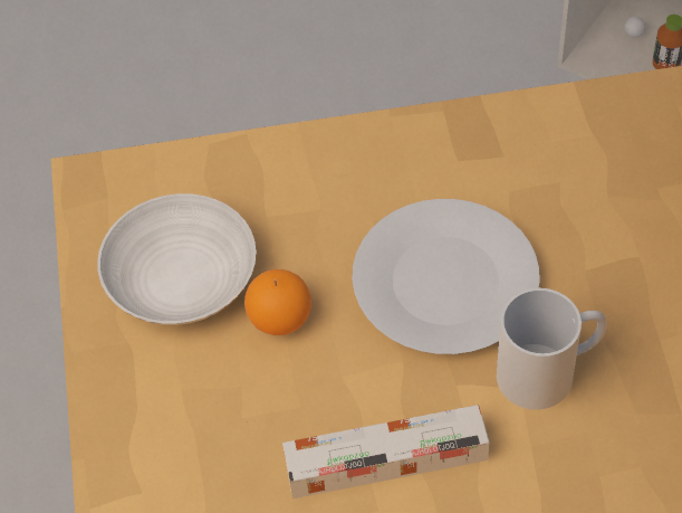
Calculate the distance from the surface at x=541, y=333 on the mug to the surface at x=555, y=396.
7 cm
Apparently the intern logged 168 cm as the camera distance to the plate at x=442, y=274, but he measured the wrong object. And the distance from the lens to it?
170 cm
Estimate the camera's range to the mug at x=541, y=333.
163 cm
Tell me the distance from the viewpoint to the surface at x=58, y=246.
175 cm
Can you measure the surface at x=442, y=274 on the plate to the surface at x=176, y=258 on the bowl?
30 cm
